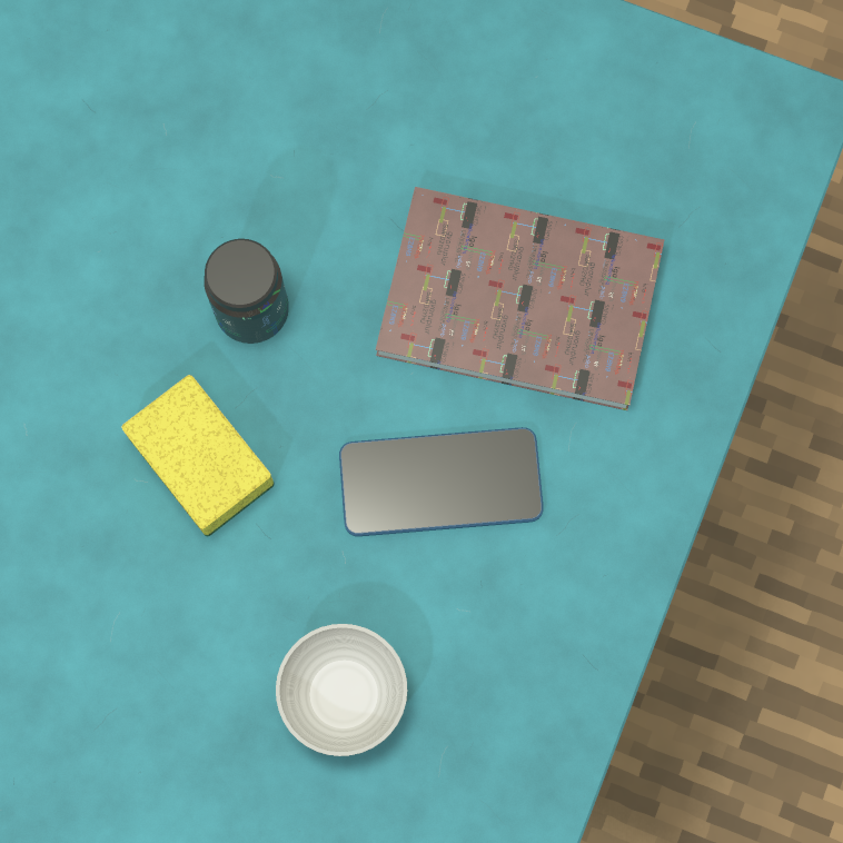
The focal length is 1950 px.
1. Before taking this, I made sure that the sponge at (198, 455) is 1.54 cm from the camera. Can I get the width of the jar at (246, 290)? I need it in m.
0.06 m
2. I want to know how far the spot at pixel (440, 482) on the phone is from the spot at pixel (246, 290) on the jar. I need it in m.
0.22 m
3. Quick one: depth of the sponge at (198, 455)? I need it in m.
That 1.54 cm doesn't fit this picture. I'd estimate 1.54 m.
